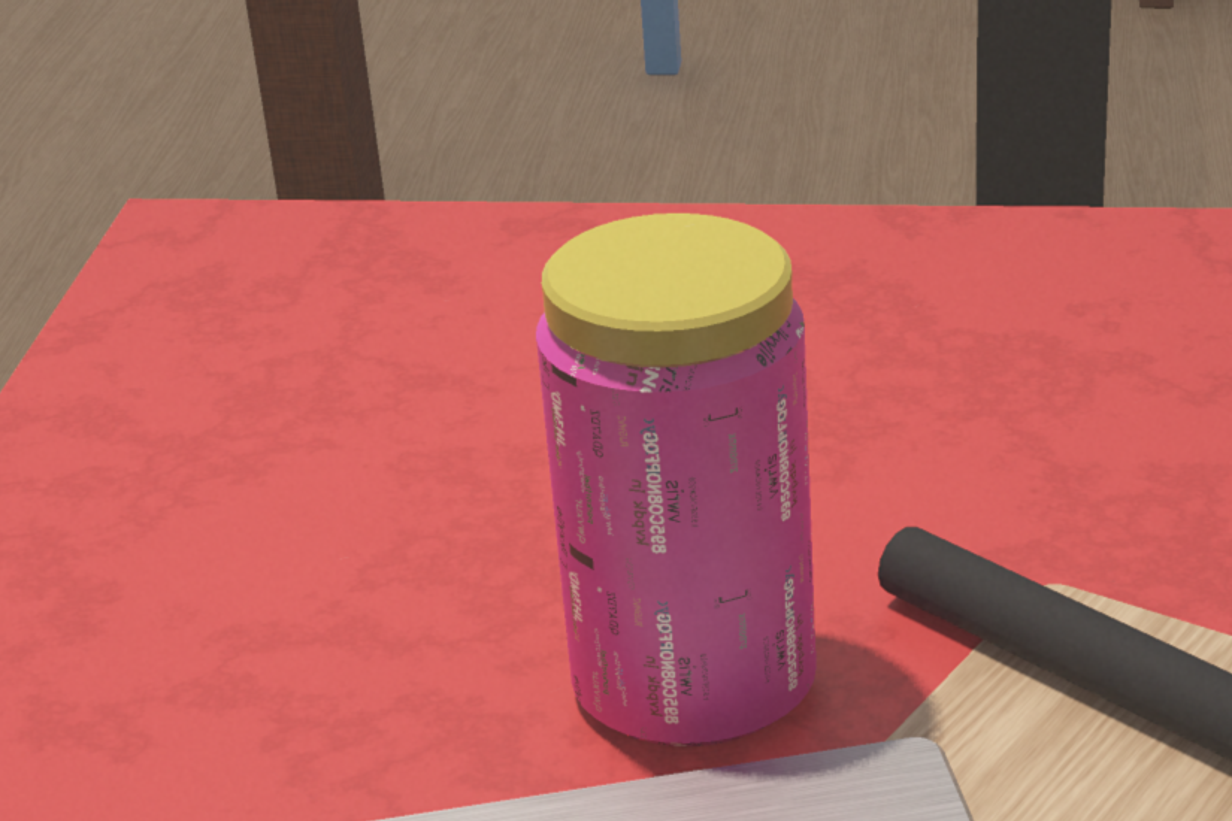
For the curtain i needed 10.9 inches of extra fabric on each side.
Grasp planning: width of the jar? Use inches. 3.1 inches.
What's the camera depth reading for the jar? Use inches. 30 inches.
